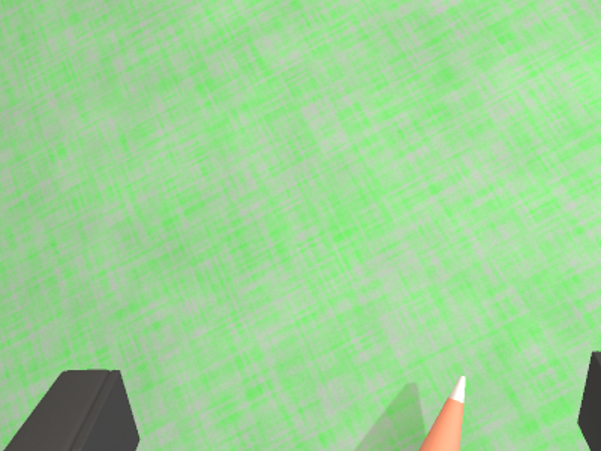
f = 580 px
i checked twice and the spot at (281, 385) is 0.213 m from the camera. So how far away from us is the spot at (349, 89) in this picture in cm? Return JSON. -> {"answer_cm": 24.1}
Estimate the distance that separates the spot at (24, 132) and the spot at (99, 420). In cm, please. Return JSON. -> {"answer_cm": 21.2}
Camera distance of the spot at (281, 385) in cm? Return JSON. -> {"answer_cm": 21.3}
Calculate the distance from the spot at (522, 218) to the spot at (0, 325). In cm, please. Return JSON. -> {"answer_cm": 21.1}
